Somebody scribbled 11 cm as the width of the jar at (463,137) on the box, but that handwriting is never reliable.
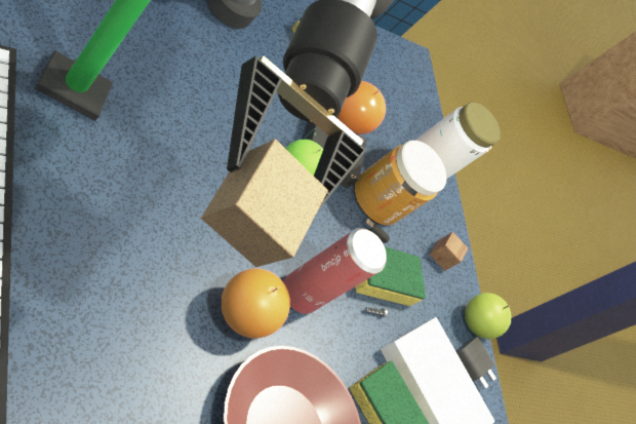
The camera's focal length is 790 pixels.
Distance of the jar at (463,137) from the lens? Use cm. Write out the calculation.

Real span ≈ 9.3 cm
Endpoints: (438, 154), (492, 115)
Apparent span = √((492 - 438)² + (154 - 115)²) = 67 px
Depth = focal length × real span / apparent span = 790 × 9.3 / 67 = 109.7 cm
